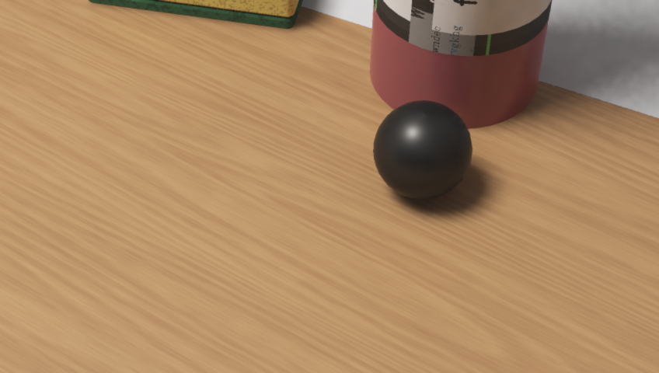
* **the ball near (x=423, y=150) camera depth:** 52.1 cm.
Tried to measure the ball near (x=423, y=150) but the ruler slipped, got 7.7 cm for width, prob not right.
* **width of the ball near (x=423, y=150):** 3.9 cm.
